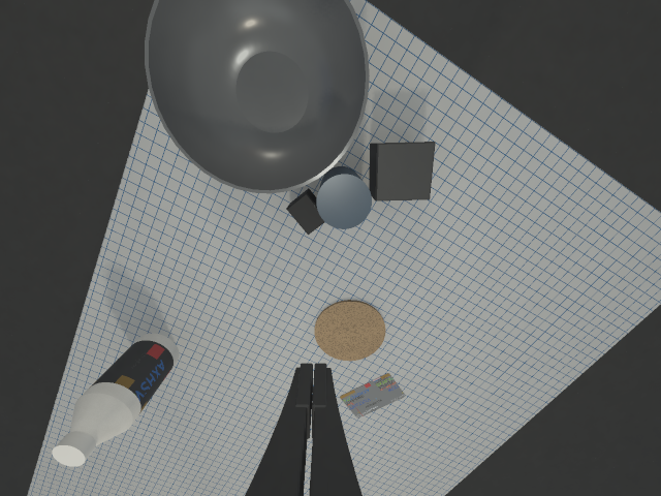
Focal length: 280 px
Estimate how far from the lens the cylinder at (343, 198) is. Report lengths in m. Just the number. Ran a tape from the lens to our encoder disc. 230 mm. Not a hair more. 0.234
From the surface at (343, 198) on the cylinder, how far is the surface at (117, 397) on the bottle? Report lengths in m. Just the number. 0.318
